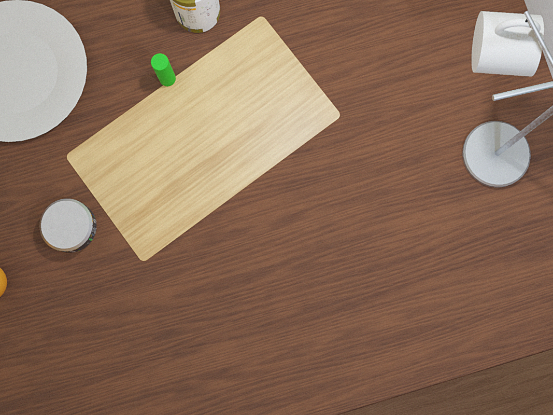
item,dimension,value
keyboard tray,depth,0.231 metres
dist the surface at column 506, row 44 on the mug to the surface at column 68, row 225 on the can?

0.713 metres.

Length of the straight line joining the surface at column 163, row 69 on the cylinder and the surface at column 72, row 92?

0.178 metres.

